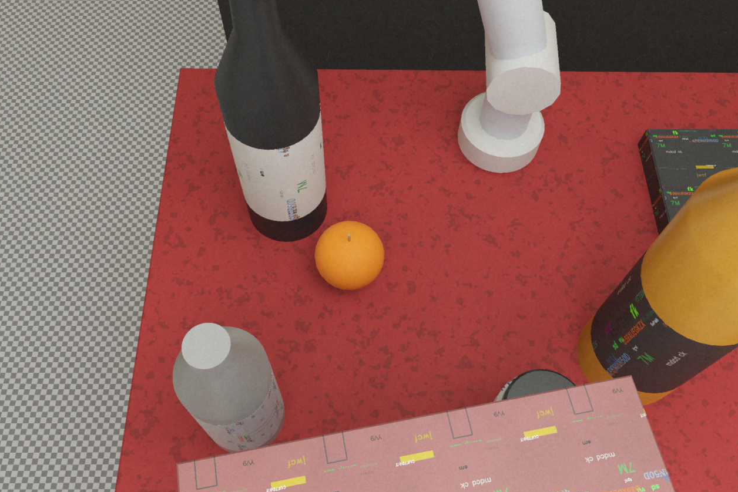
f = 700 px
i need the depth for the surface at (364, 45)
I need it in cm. 108.8 cm
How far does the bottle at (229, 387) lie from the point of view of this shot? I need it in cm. 45 cm
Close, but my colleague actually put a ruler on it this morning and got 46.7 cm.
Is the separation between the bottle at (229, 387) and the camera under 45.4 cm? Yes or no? no
